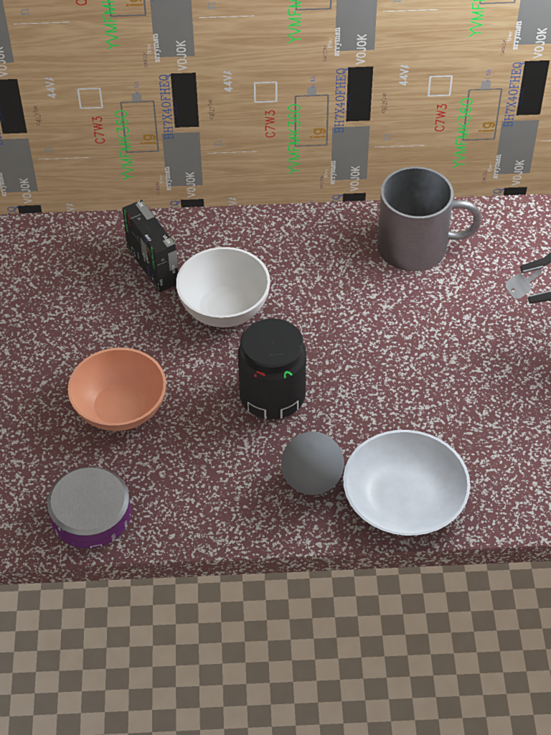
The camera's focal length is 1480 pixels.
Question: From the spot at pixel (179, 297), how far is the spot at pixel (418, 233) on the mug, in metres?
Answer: 0.29

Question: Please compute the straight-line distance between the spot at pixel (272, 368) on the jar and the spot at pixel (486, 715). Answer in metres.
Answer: 1.03

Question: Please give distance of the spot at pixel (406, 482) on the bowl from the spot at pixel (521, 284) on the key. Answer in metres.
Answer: 0.25

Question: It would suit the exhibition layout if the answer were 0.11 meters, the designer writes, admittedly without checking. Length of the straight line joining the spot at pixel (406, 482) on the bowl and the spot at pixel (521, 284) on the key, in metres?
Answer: 0.25

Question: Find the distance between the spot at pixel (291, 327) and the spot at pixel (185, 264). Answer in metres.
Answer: 0.19

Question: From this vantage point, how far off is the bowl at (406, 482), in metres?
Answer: 1.58

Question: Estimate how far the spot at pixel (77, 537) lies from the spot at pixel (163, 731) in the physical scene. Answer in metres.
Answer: 0.93

